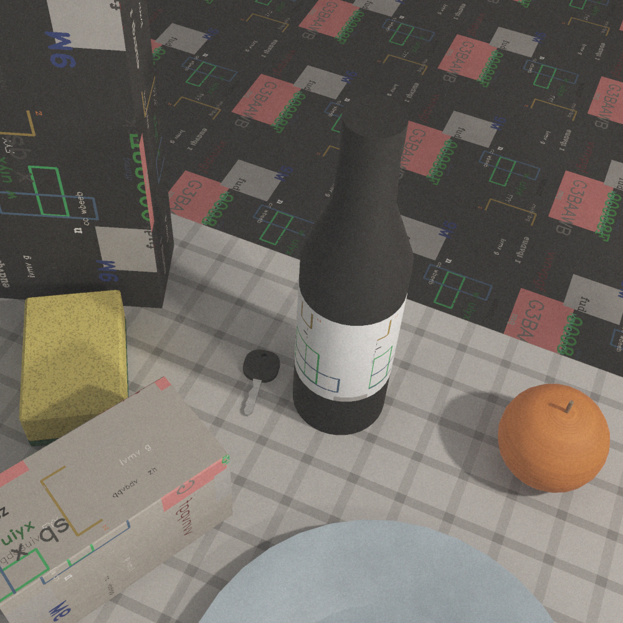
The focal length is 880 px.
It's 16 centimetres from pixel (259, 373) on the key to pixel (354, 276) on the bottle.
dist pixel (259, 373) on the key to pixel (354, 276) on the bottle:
16 centimetres.
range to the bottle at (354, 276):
44.2 centimetres.
